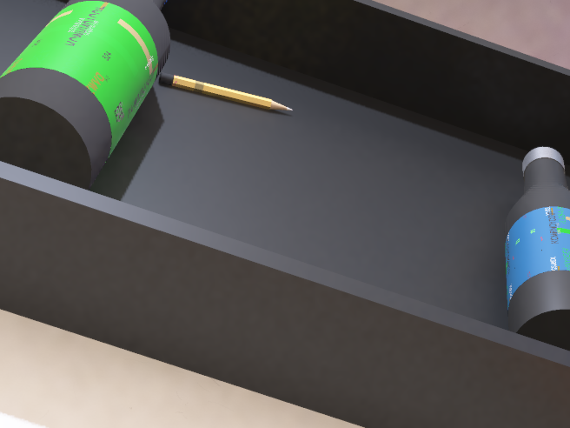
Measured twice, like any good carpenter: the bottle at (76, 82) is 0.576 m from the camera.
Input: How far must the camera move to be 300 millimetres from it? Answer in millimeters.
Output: 276 millimetres
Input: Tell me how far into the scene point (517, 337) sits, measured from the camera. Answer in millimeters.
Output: 507 millimetres
